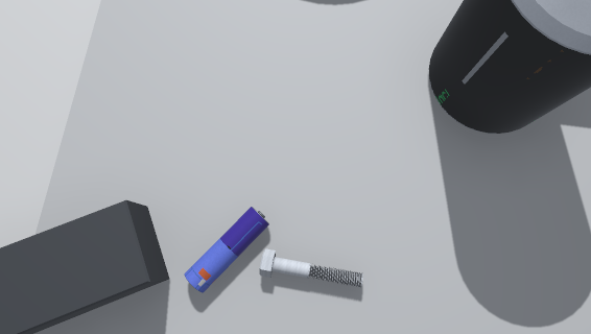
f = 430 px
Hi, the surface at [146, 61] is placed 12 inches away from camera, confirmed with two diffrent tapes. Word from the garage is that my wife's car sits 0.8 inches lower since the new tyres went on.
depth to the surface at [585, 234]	10.7 inches
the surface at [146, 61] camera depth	12 inches
